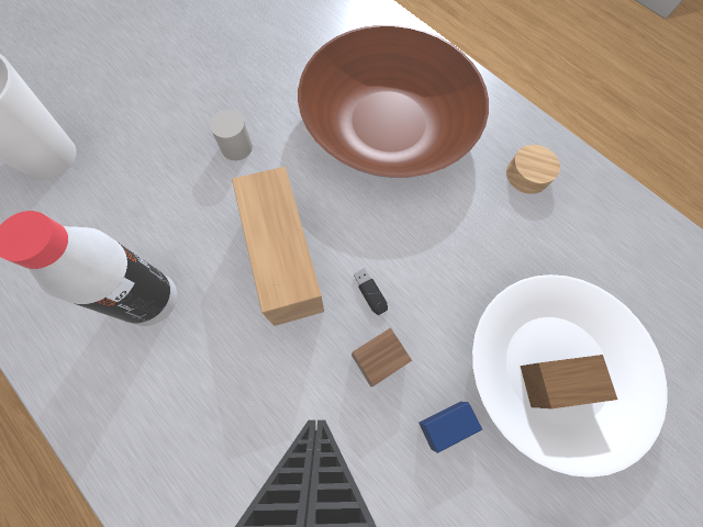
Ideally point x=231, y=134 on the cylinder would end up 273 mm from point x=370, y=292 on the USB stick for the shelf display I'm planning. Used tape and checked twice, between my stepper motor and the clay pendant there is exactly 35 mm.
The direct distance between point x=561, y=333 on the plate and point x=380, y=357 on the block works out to 170 mm.
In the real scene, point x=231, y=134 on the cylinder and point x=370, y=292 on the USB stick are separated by 200 mm, point to point.
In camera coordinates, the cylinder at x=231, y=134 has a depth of 355 mm.
